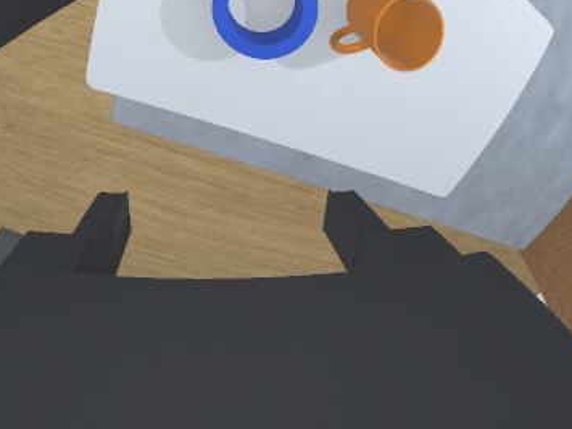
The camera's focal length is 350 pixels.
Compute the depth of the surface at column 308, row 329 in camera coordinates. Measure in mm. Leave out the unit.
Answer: 45
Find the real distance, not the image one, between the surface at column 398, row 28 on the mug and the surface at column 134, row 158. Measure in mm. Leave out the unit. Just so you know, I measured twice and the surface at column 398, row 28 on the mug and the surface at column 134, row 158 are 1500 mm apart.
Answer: 1500
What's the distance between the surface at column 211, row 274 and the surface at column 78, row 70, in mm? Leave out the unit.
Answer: 1577
